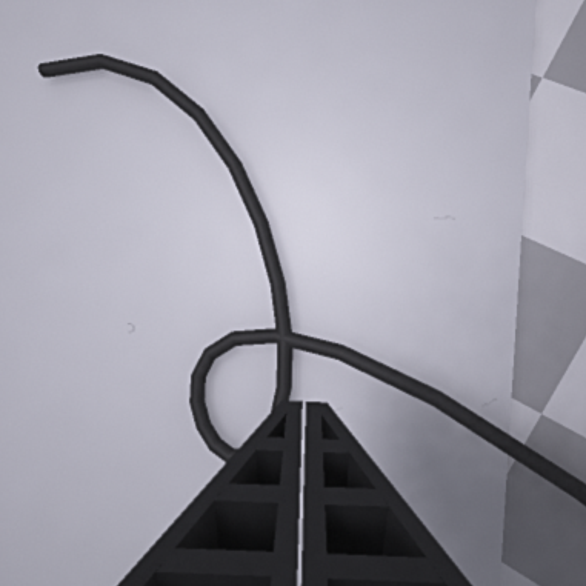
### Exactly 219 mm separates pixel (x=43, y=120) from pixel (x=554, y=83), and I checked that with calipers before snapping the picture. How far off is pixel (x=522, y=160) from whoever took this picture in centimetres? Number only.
15.3

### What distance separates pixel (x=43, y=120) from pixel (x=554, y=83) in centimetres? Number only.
21.9

